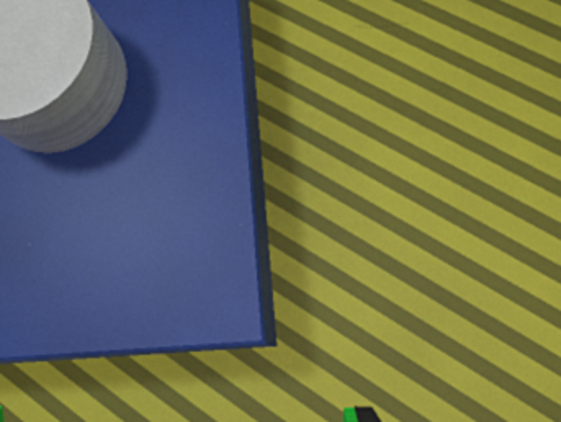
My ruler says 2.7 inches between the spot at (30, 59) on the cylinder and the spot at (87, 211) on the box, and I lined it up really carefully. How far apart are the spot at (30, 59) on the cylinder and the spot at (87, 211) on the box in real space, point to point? 2.7 inches
